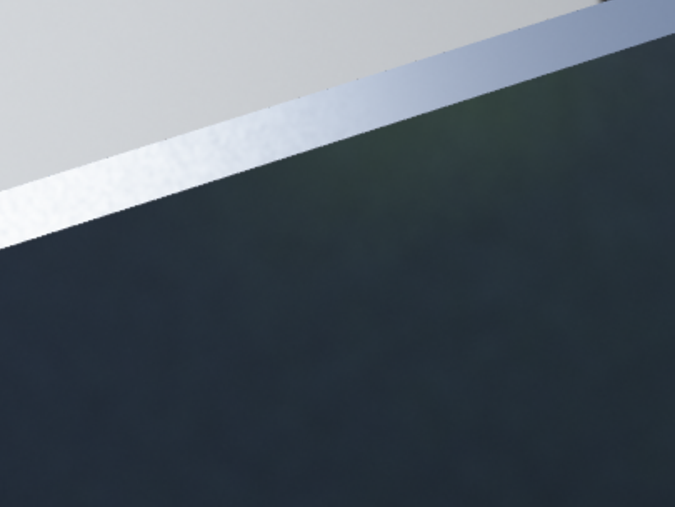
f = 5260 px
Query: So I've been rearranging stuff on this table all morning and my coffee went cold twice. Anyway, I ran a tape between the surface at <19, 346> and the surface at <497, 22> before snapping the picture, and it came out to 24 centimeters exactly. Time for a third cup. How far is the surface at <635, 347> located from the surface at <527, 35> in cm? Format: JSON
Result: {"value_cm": 4.5}
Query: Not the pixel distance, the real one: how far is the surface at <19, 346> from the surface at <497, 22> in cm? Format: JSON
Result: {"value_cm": 24}
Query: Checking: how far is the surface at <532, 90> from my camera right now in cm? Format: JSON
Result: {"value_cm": 61.5}
